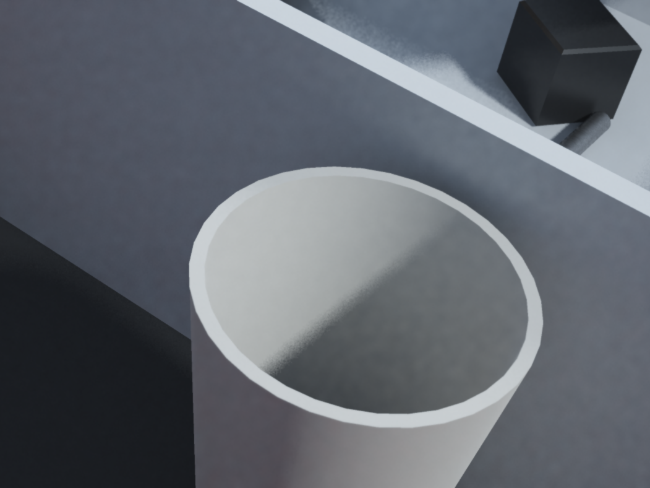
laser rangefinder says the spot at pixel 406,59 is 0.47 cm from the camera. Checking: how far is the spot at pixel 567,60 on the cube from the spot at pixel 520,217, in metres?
0.198 meters
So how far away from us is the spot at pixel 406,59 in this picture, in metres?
I think there's been a mix-up: it looks like 0.473 meters, not 0.47 cm.
